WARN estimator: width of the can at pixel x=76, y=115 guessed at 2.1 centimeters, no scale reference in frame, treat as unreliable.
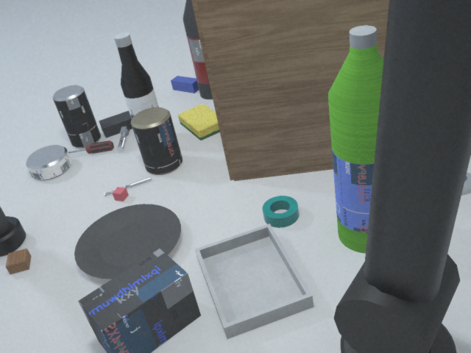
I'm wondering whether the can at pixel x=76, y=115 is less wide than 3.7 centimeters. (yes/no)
no
